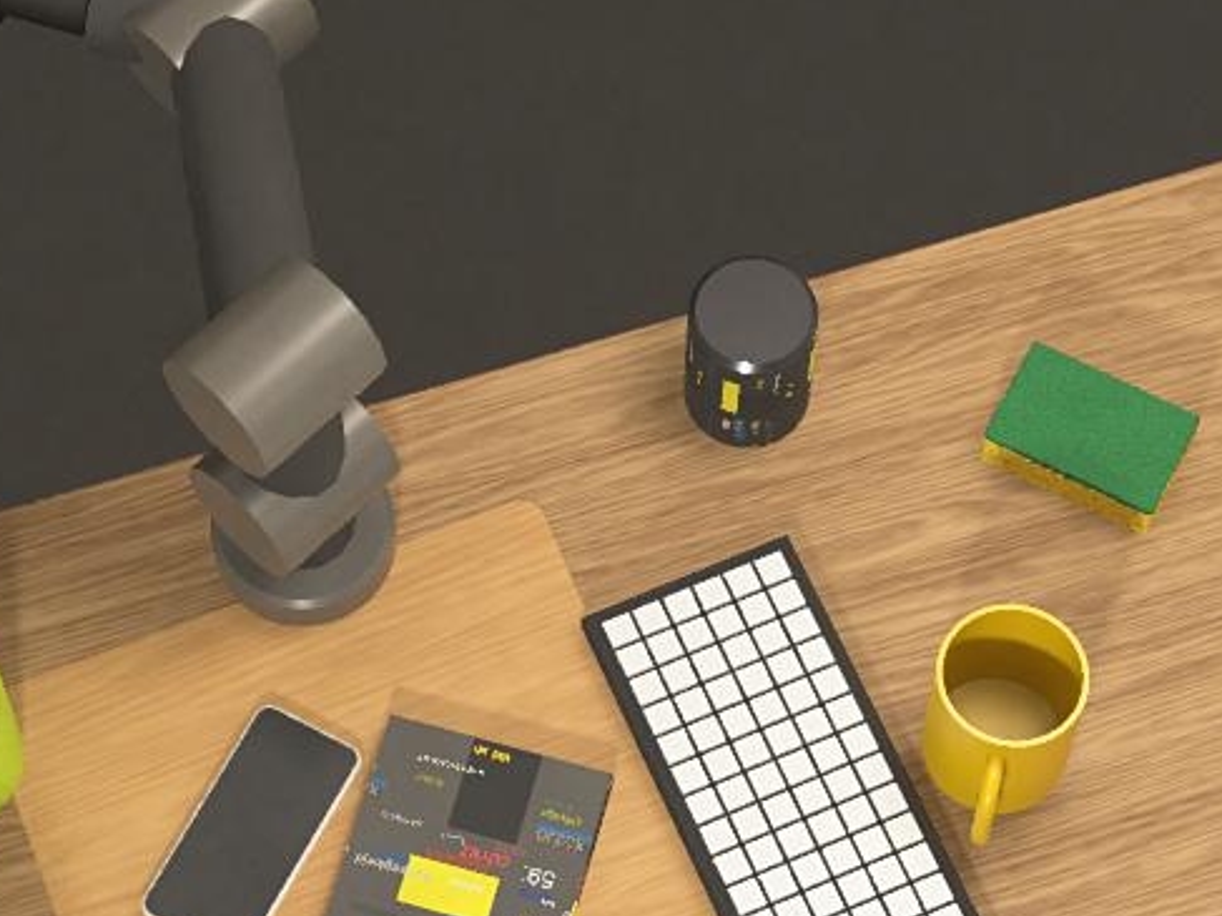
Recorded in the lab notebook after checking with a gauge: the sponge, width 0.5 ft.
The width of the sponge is 0.5 ft.
